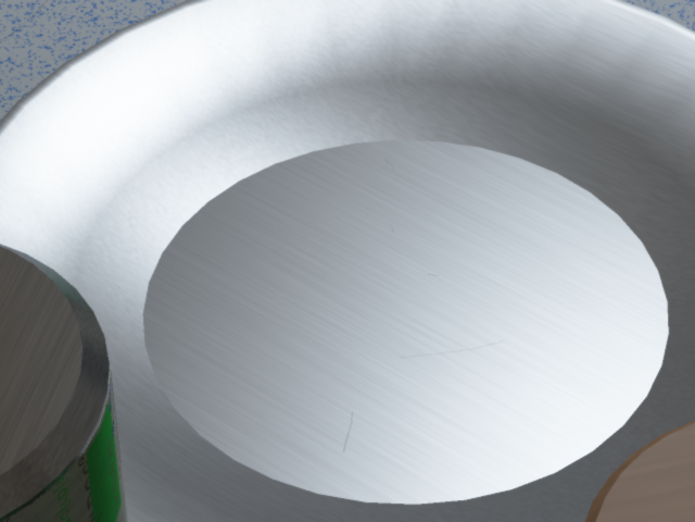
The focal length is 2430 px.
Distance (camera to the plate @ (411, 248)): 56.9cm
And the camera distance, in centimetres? The depth is 56.9 cm.
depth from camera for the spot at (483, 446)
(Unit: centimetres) 52.2 cm from the camera.
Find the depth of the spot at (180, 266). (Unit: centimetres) 56.5 cm from the camera.
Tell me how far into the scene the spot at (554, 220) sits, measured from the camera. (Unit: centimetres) Depth: 57.6 cm.
